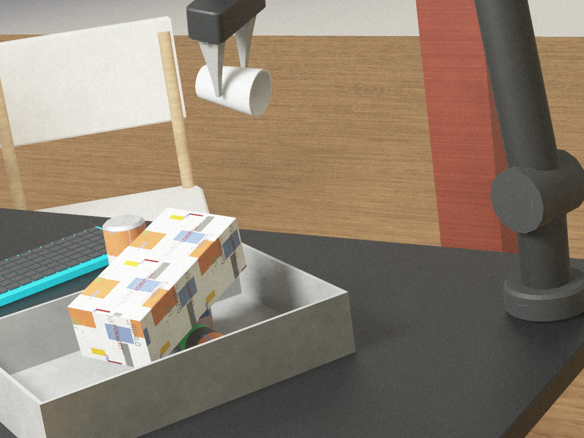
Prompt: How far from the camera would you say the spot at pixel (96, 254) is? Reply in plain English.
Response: The spot at pixel (96, 254) sits about 208 centimetres away.

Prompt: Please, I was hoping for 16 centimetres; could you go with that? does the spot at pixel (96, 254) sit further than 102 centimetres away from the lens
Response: yes

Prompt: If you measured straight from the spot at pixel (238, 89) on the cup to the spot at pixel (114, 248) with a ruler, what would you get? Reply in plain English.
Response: About 32 centimetres apart.

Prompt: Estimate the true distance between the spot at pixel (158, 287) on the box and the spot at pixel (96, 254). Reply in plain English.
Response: That's roughly 49 centimetres.

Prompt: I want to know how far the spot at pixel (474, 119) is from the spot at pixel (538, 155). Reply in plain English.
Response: Straight line: 116 centimetres.

